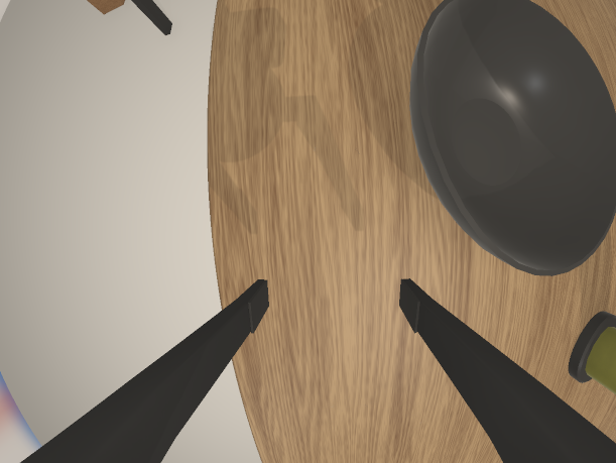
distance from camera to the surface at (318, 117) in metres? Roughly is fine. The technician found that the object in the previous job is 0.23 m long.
0.17 m
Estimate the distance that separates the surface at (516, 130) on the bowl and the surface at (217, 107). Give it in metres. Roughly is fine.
0.23 m
